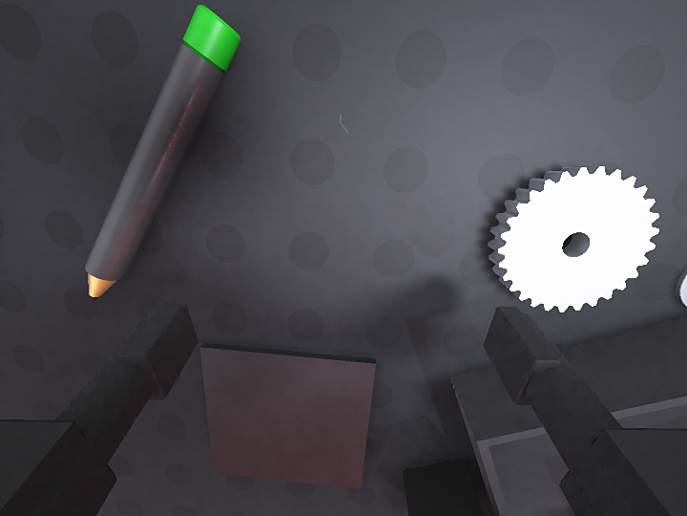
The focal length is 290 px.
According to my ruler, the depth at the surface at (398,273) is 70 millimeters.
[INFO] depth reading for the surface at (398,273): 70 millimeters
